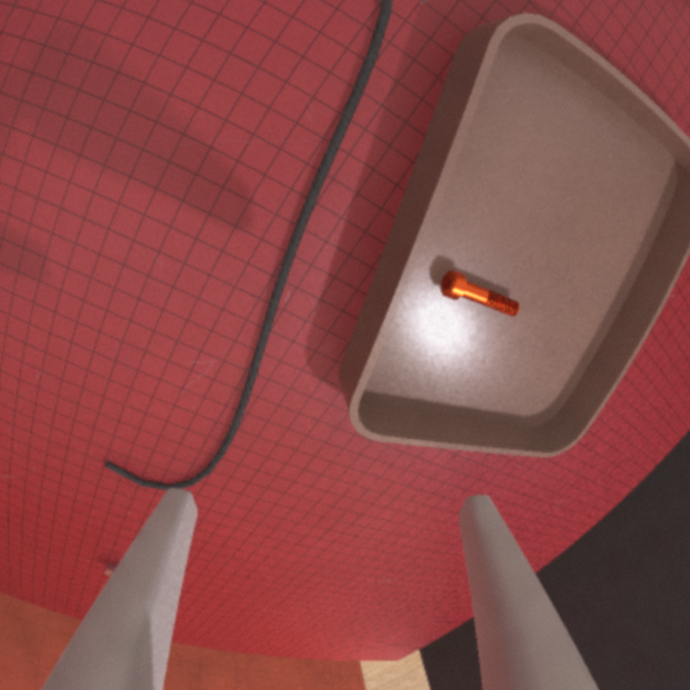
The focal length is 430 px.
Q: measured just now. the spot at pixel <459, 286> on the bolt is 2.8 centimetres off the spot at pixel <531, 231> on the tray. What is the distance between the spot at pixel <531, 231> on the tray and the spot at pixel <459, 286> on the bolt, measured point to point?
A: 2.8 centimetres
